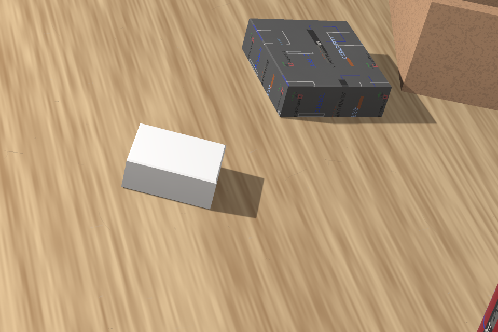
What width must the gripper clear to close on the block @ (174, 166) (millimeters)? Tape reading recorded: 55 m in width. 55 m can't be right. It looks like about 55 mm.
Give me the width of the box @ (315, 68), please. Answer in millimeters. Around 90 mm, I'd say.
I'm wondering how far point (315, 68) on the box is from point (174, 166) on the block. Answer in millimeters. roughly 163 mm
